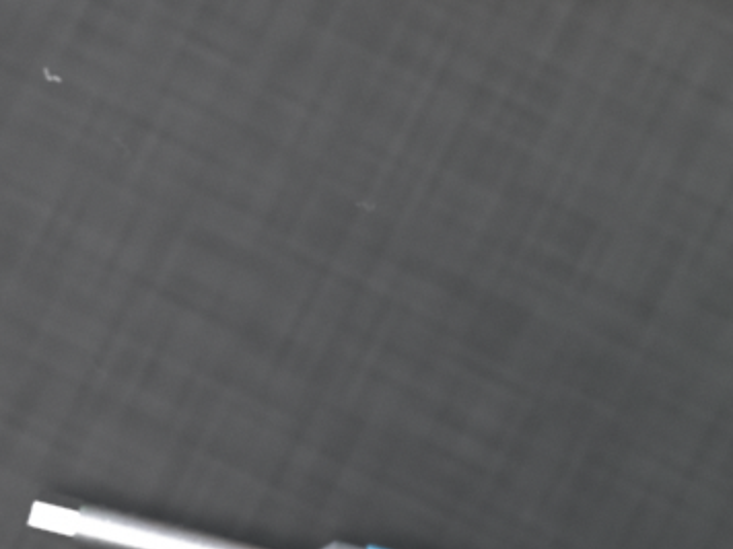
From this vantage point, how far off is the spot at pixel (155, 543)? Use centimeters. About 29 centimeters.
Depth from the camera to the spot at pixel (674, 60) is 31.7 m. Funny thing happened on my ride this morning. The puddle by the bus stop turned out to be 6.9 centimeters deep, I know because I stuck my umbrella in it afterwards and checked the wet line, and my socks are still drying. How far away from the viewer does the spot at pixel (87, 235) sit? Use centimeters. Around 30.6 centimeters.
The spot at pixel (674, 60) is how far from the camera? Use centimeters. About 31.7 centimeters, going by the photo. Is 31.7 m a typo?
